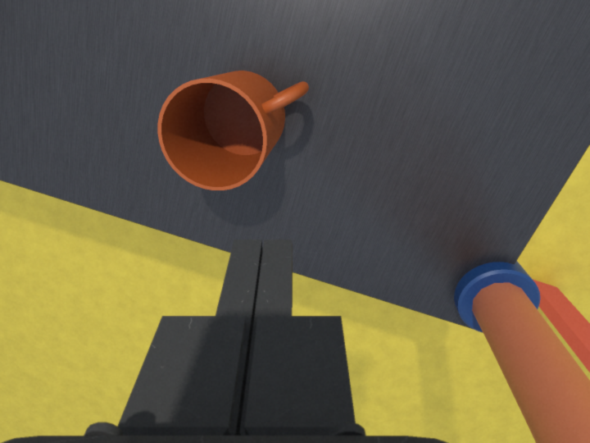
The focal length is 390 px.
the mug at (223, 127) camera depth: 16.5 in.
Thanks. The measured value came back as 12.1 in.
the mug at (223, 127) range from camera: 12.1 in.
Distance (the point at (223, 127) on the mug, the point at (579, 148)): 10.5 in.
